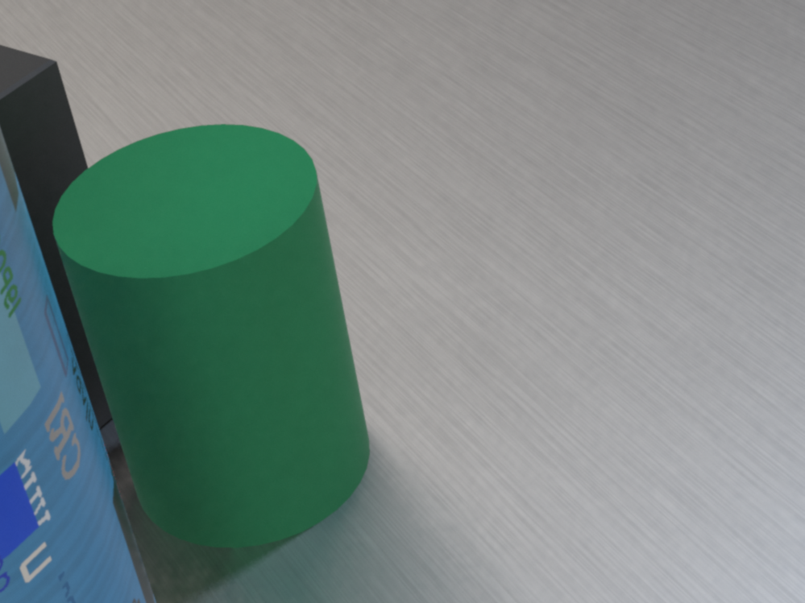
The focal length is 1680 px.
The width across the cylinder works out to 0.054 m.
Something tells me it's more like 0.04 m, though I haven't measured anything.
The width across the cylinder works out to 0.054 m.
